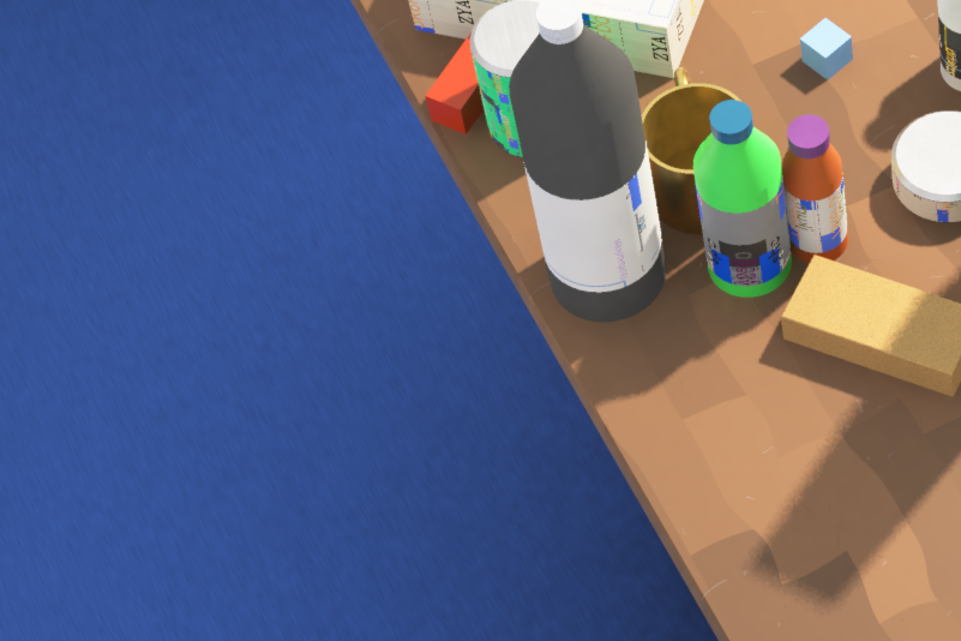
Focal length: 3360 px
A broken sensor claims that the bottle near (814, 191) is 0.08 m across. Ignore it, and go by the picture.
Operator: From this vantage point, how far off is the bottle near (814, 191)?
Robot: roughly 2.44 m
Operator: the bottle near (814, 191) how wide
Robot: roughly 0.04 m
